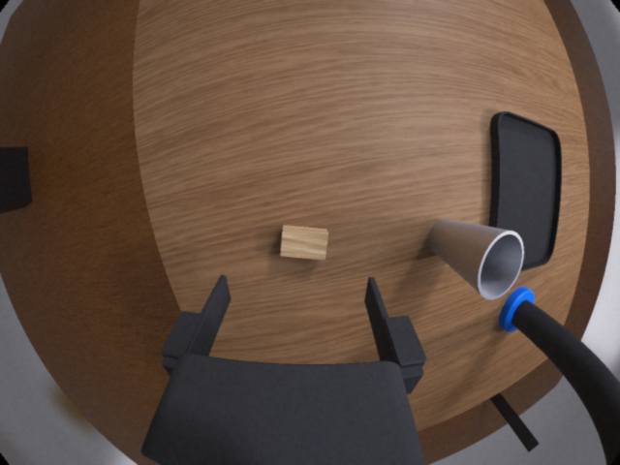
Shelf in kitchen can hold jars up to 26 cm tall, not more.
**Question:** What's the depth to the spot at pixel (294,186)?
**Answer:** ~24.9 cm

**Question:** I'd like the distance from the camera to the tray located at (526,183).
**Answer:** ~25.7 cm

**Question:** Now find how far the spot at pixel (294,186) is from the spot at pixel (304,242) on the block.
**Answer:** ~6.1 cm

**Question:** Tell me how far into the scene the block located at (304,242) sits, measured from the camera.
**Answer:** ~24.3 cm

